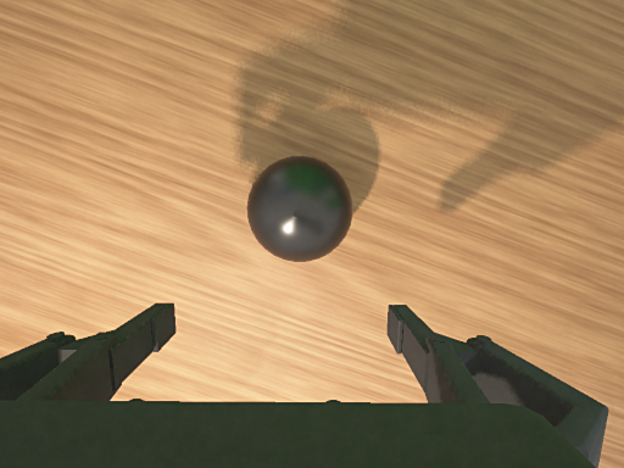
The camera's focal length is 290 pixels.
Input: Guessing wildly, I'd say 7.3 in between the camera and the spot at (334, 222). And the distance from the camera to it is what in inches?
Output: 6 in, roughly.
